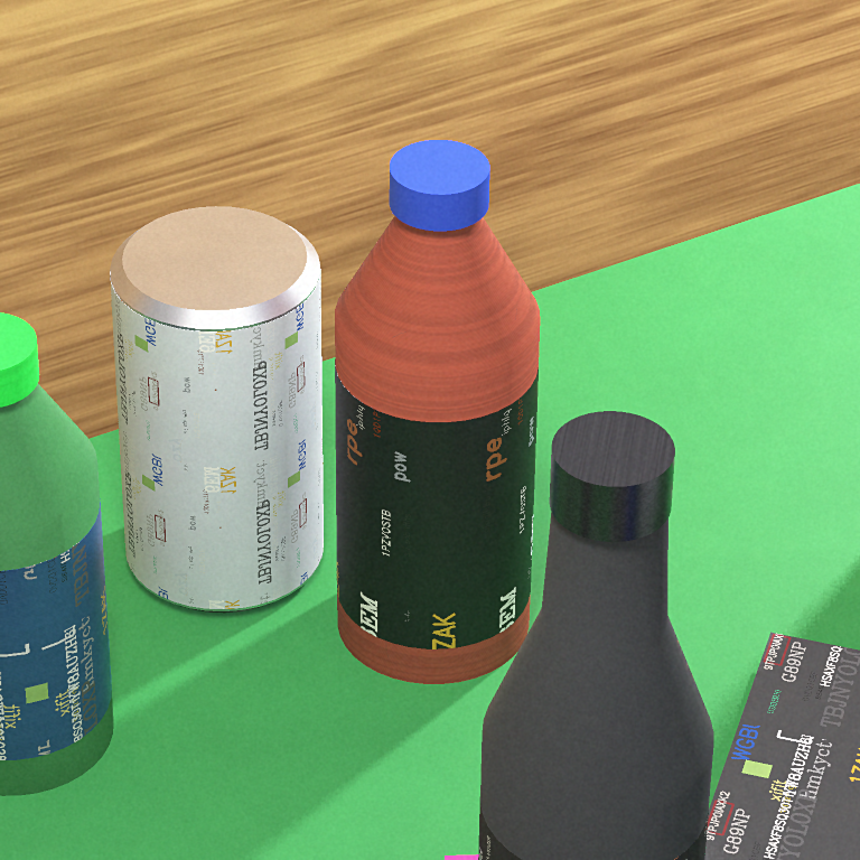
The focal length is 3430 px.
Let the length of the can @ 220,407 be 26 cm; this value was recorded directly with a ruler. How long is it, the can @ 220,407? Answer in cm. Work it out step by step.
True size = 26.0 cm (your figure)
No estimate is needed, so the answer is 26.0 cm.
